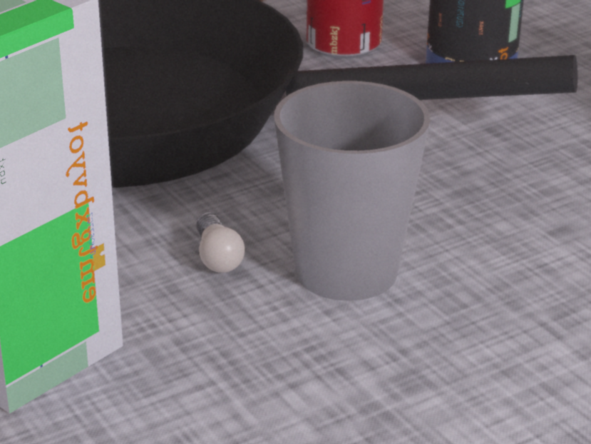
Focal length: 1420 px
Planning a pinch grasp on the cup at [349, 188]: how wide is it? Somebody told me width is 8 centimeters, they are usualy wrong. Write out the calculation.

Depth: about 72.0 cm
Opposite edges: (282, 175), (412, 203)
Size in the image = sqrt((412 - 282)^2 + (203 - 175)^2) = 133 px
Real size = depth * size in the image / focal length = 72.0 * 133 / 1420 = 6.7 cm
